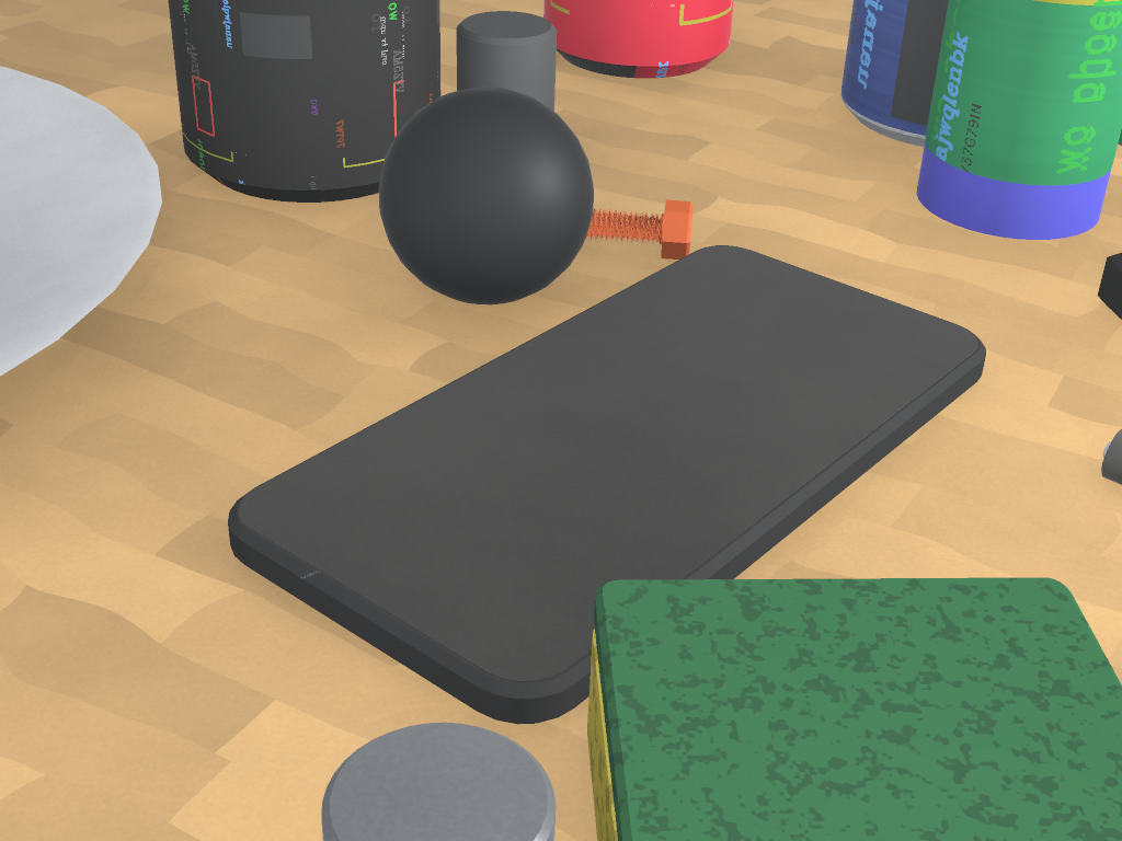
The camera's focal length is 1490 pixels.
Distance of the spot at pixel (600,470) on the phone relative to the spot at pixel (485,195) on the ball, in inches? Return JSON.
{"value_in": 2.9}
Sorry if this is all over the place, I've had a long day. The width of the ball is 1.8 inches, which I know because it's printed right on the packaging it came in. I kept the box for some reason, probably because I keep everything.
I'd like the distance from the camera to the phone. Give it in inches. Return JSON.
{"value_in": 10.5}
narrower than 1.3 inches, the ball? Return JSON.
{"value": false}
